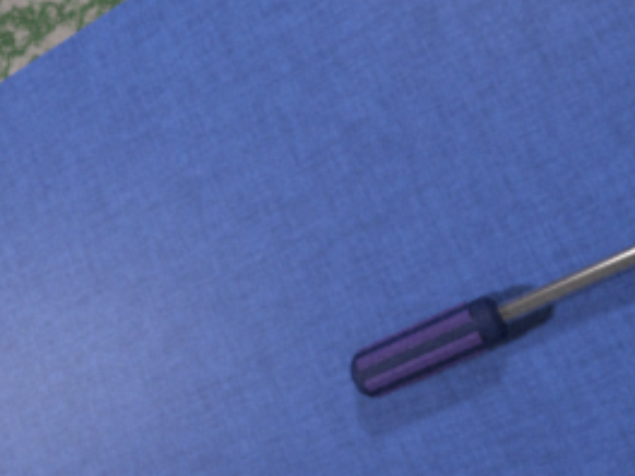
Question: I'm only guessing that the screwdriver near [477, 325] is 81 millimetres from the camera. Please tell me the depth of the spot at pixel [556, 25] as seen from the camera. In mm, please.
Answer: 204 millimetres

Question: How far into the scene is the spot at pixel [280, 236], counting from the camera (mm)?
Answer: 241 millimetres

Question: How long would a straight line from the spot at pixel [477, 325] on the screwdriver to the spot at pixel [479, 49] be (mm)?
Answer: 111 millimetres

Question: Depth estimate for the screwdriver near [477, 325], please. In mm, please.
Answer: 195 millimetres

